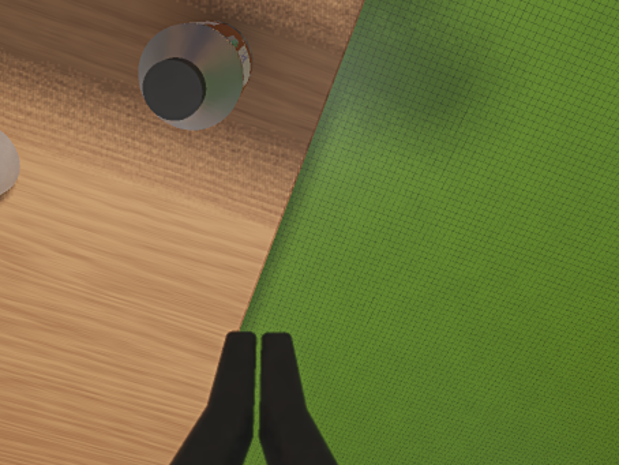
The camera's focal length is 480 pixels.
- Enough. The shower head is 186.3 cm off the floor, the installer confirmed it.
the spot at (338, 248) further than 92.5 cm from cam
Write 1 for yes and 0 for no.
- 1
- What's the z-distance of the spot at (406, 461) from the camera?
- 152.2 cm
